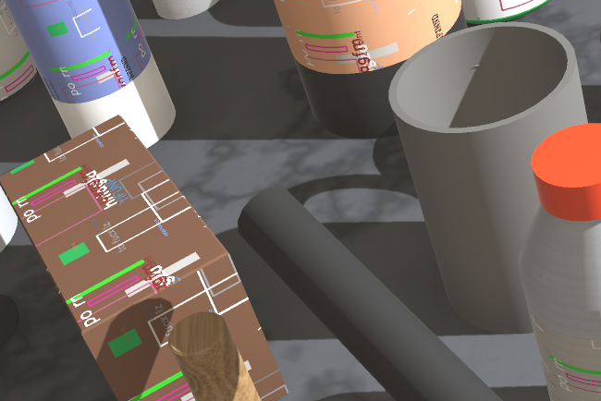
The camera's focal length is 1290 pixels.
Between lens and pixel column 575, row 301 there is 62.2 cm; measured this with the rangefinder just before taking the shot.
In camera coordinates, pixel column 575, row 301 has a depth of 62.2 cm.
